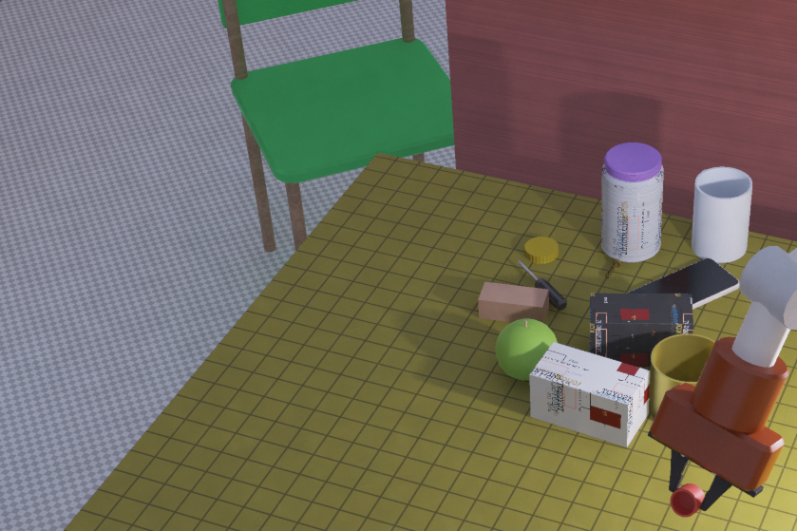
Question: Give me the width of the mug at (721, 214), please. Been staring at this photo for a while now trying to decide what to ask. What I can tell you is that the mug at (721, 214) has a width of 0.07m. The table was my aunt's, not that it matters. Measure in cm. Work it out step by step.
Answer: True size = 7.0 cm (from the question)
So the width is 7.0 cm.
